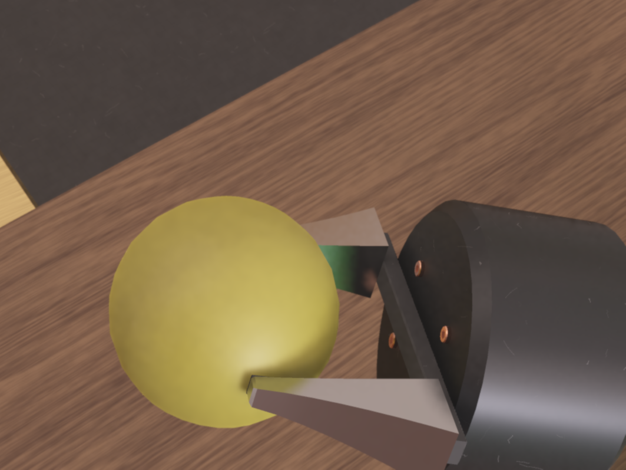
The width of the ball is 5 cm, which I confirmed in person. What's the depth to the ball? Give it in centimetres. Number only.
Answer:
31
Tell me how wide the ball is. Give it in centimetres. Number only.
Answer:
5
